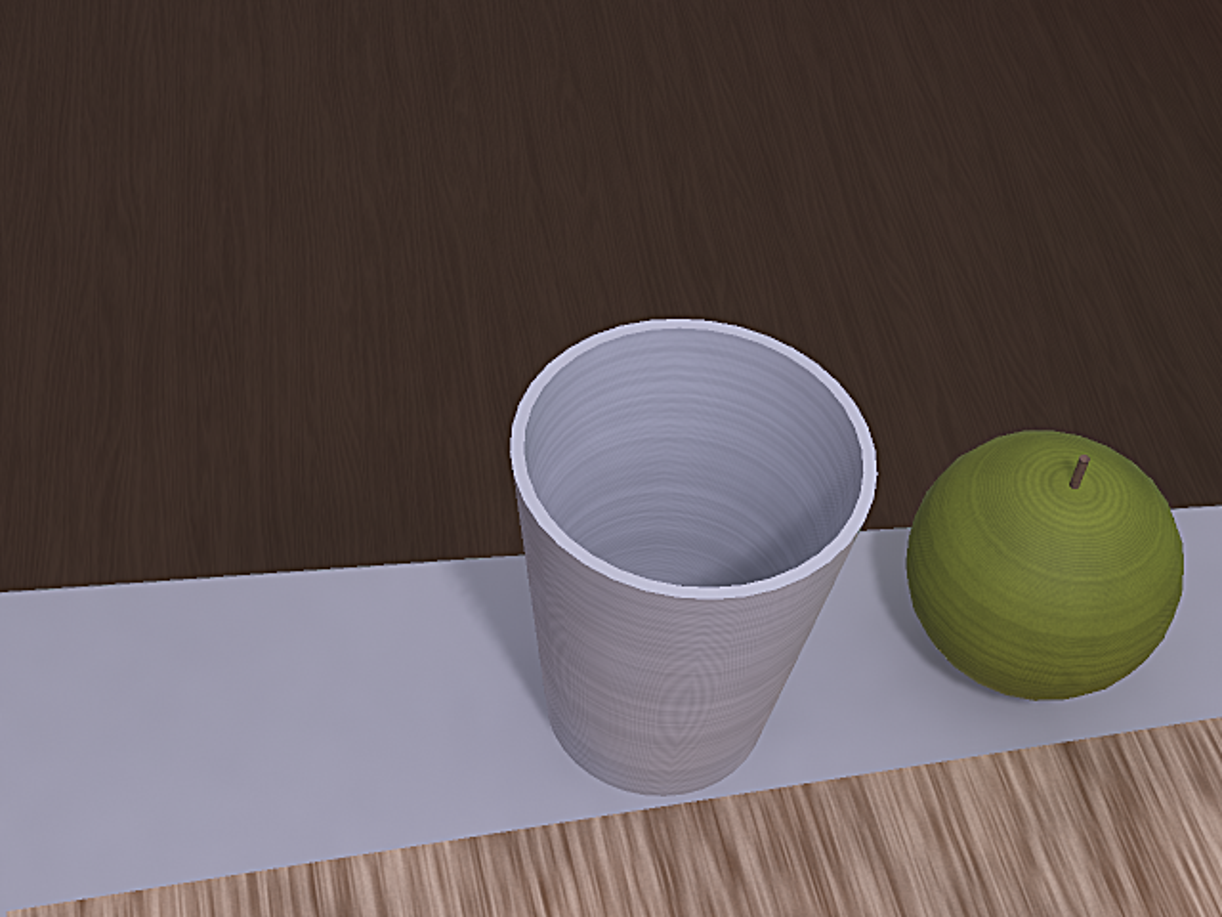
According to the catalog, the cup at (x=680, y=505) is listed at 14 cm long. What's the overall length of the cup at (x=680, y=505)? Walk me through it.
Physical size: about 14.0 cm (from the question)
There's nothing to calculate: the length is 14.0 cm.
